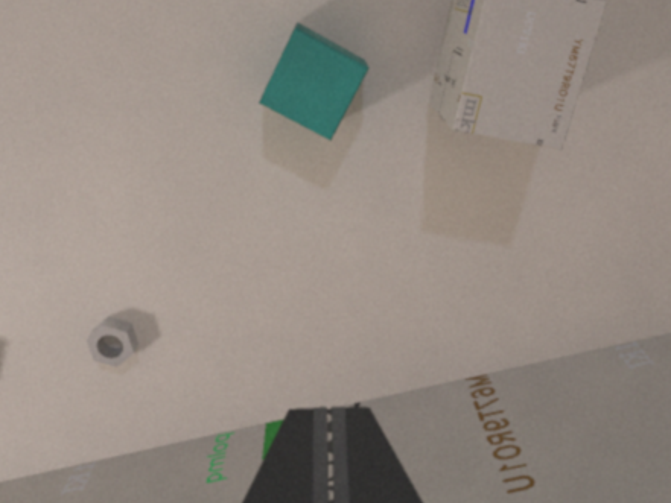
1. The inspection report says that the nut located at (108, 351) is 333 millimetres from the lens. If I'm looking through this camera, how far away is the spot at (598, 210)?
Approx. 320 millimetres.
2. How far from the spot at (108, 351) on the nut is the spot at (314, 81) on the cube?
Approx. 159 millimetres.
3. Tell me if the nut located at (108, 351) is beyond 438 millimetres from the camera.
No.
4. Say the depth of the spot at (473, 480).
Approx. 279 millimetres.
